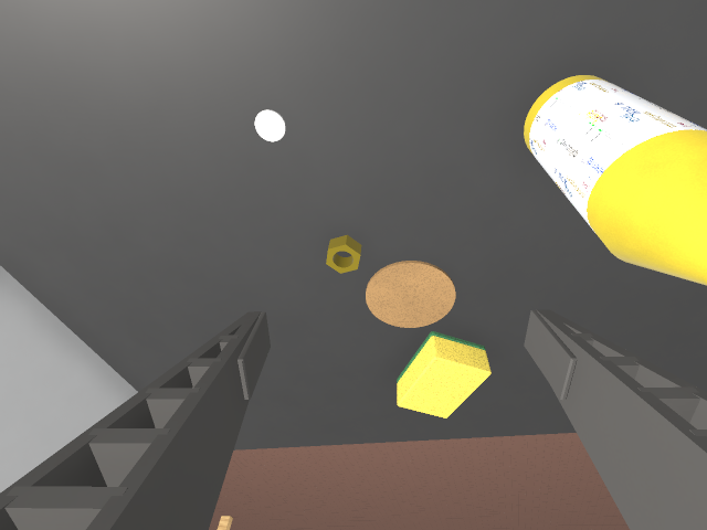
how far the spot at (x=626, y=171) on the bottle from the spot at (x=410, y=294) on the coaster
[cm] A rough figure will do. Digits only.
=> 25
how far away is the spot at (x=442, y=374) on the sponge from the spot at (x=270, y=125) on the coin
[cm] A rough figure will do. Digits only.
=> 32
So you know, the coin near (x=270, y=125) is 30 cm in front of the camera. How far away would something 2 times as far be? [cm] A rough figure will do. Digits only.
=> 60
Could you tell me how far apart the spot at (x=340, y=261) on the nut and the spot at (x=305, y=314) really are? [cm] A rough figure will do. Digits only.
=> 10
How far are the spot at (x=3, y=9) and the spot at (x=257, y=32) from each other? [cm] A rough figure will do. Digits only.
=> 19
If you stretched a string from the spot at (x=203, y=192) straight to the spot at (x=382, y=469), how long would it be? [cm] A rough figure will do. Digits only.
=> 218
